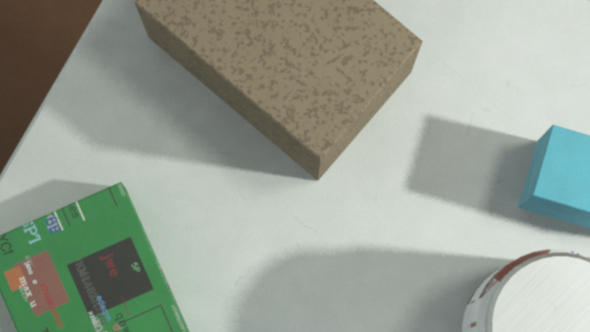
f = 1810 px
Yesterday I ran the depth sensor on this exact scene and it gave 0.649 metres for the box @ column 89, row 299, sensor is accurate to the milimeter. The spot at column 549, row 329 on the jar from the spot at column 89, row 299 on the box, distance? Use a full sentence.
Going straight from the spot at column 549, row 329 on the jar to the spot at column 89, row 299 on the box covers 0.167 metres.
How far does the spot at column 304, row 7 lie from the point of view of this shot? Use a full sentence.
The distance between the lens and the spot at column 304, row 7 is 0.619 metres.
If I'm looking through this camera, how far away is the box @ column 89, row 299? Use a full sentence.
The range from the camera to the box @ column 89, row 299 is 0.649 metres.
